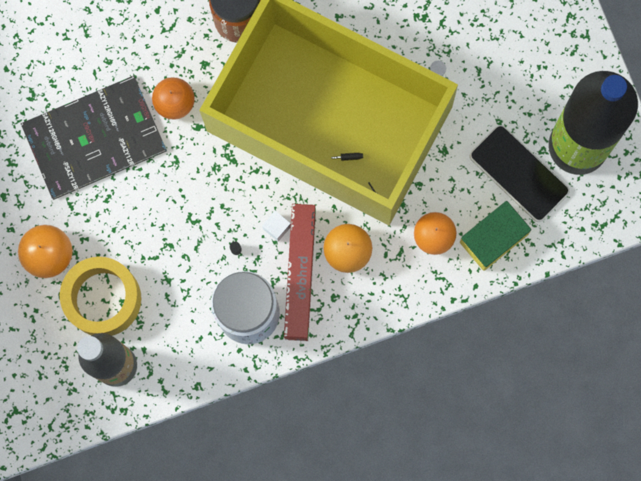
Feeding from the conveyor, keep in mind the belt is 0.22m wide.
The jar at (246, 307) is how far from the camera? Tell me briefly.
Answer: The jar at (246, 307) is at a depth of 2.07m.
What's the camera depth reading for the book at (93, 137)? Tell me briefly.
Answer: Measured from the camera, the book at (93, 137) is 2.23m away.
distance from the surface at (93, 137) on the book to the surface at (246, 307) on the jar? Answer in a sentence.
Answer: From the surface at (93, 137) on the book to the surface at (246, 307) on the jar it is 0.37m.
